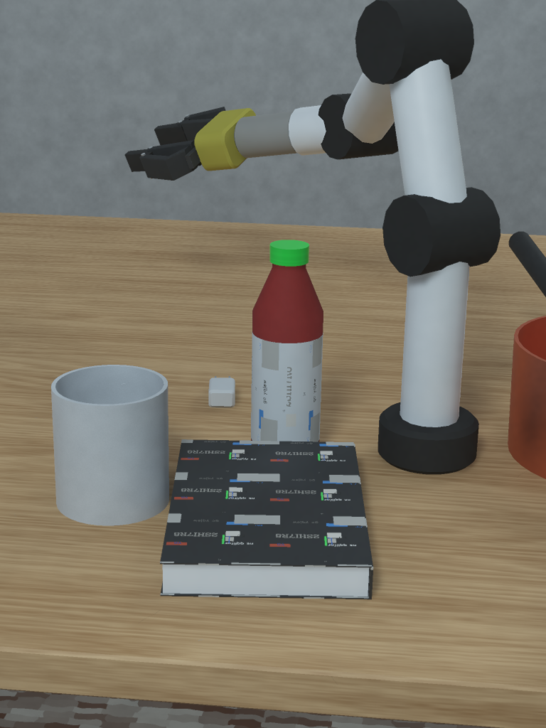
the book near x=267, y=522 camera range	84.7 cm
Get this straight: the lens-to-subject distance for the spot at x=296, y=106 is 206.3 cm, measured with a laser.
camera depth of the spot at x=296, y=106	206.3 cm
